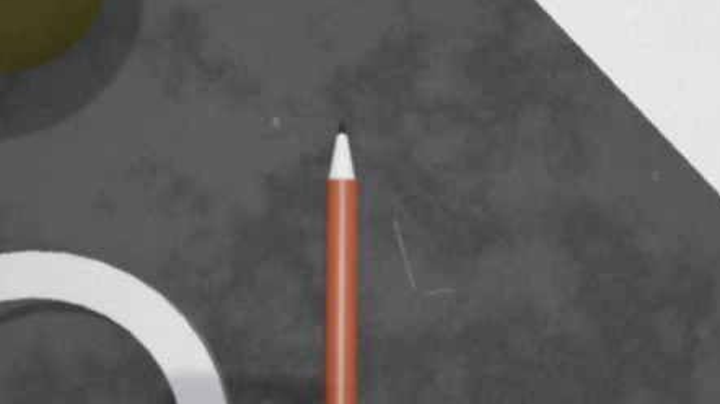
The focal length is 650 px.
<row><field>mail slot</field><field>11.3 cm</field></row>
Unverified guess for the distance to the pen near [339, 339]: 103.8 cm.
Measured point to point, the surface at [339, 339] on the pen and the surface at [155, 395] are 5.4 cm apart.
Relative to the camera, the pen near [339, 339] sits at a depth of 18.1 cm.
